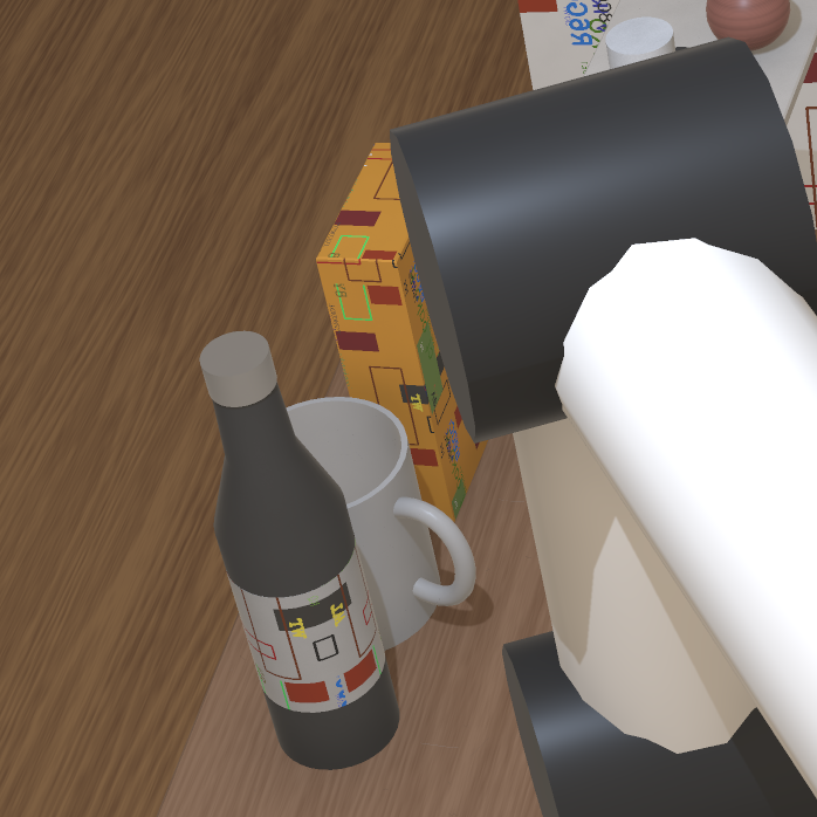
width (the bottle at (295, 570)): 59 millimeters
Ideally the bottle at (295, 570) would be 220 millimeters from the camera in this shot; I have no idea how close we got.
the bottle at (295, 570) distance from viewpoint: 1133 millimeters
